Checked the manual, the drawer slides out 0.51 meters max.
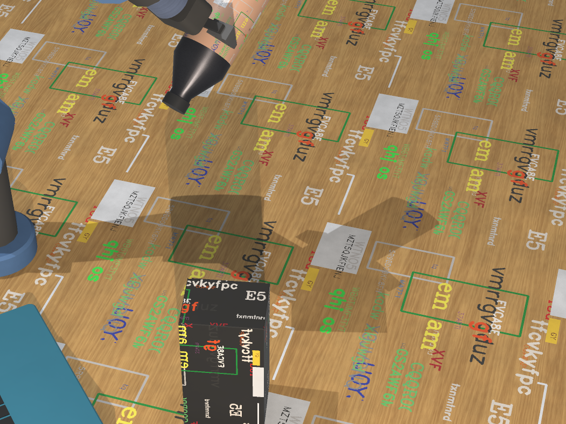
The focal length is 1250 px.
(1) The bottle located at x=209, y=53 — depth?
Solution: 1.4 meters
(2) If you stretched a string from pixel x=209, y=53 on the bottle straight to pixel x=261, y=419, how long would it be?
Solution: 0.42 meters
